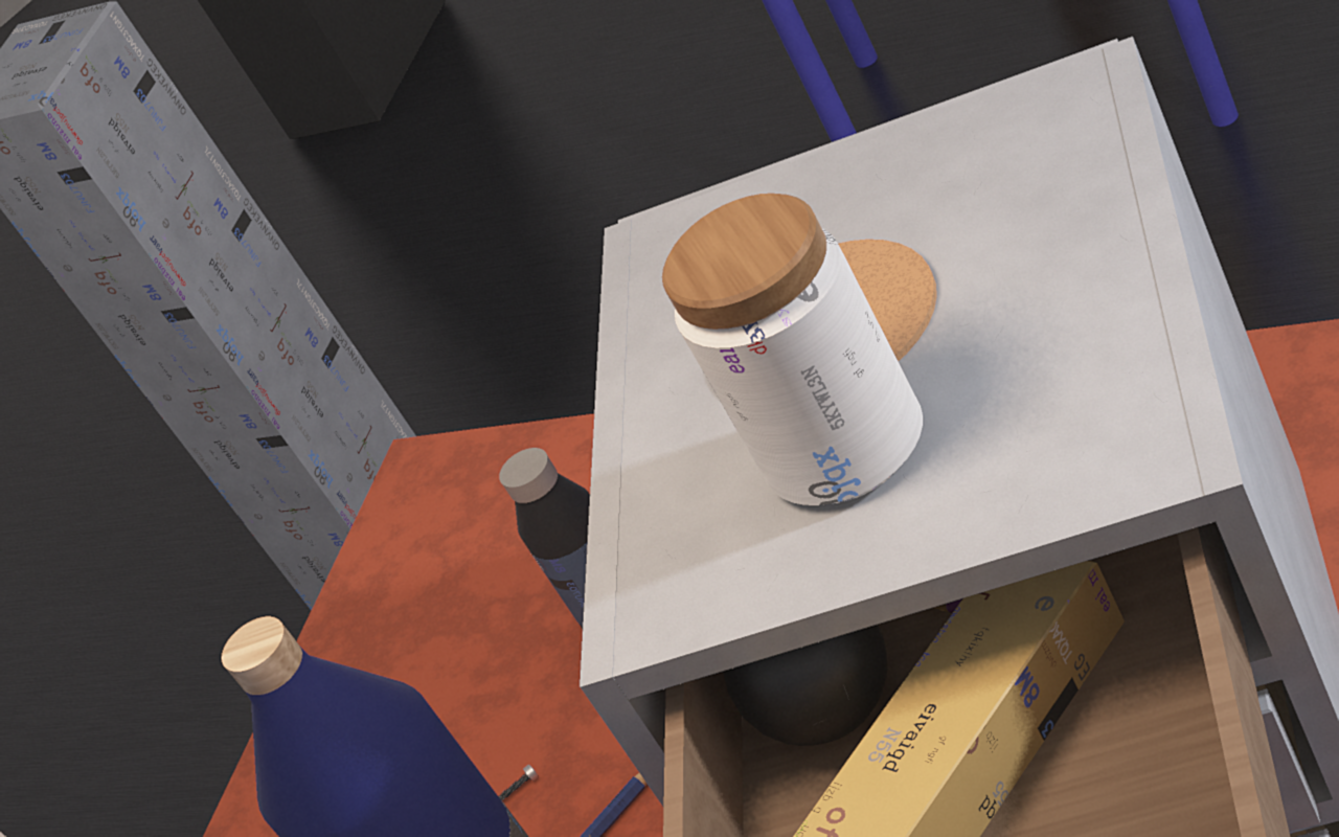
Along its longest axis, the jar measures 0.126 m.
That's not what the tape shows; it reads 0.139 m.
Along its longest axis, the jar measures 0.139 m.
